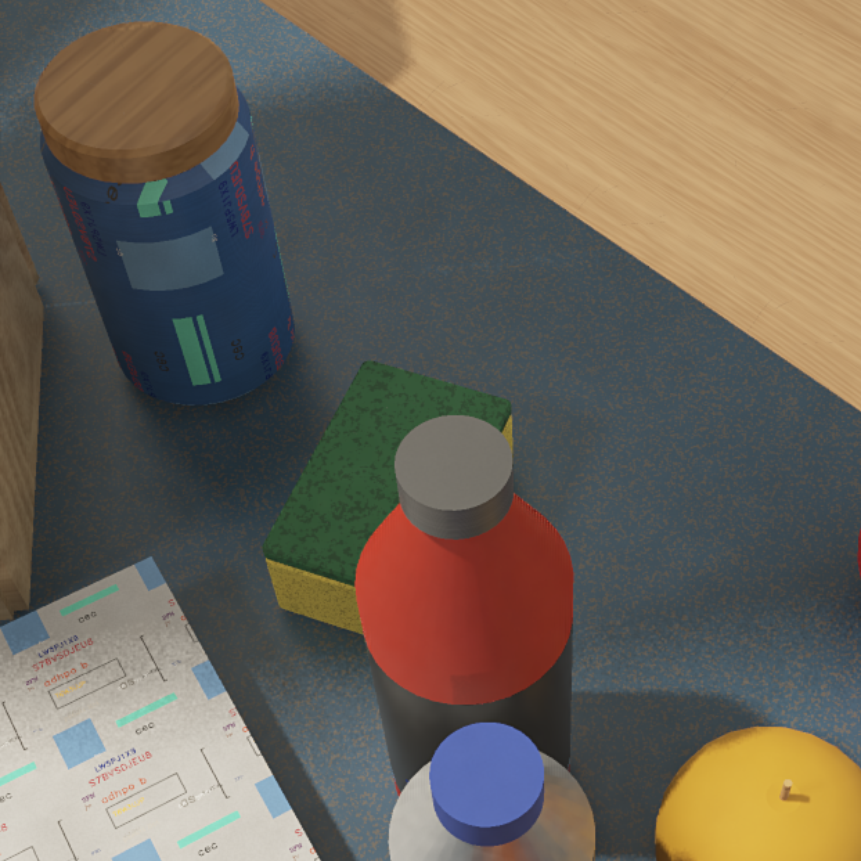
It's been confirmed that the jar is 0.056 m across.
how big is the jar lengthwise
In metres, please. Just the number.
0.112
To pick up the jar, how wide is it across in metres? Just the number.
0.056
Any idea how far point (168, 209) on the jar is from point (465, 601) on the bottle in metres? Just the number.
0.167
